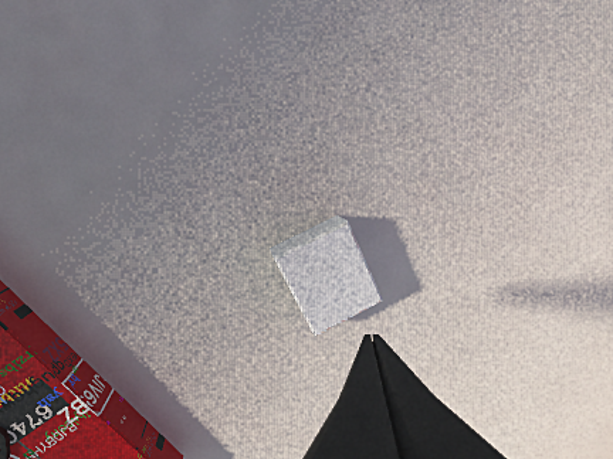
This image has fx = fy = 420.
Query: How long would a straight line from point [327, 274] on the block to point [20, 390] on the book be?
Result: 14.3 cm.
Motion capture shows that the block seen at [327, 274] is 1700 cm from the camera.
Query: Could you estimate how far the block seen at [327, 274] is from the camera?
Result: 1700 cm can't be right. It looks like about 20.2 cm.
